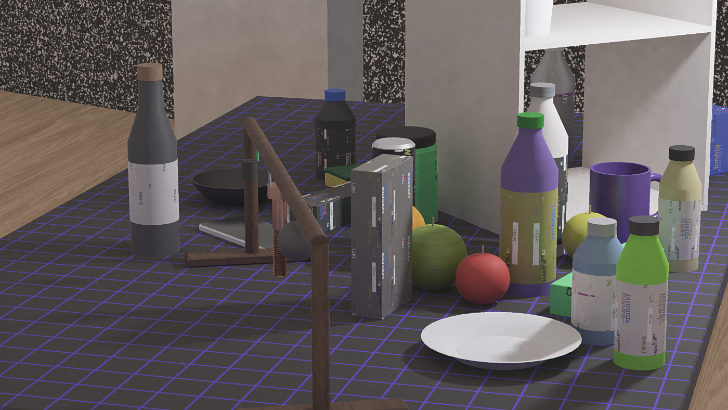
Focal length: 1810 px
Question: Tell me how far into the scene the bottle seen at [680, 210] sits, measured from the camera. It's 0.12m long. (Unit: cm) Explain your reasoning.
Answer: Real span: about 12.0 cm (given)
Edge pixels: (676, 271), (682, 145)
Span in the image = sqrt((682 - 676)^2 + (271 - 145)^2) = 126 px
Depth = focal length * real span / span in the image = 1810 * 12.0 / 126 = 172.4 cm
